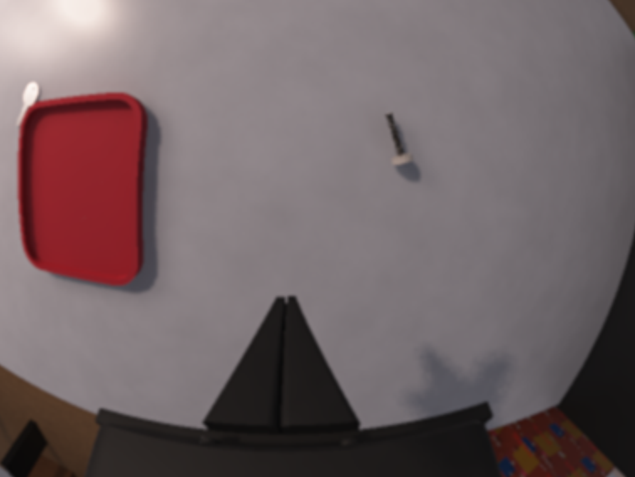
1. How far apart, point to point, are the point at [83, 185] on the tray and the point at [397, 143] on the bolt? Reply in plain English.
A straight line from the point at [83, 185] on the tray to the point at [397, 143] on the bolt would be 29.9 cm long.
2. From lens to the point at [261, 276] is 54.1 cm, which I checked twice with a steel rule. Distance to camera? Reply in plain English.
Seen from the camera, the point at [261, 276] lies at a depth of 54.1 cm.
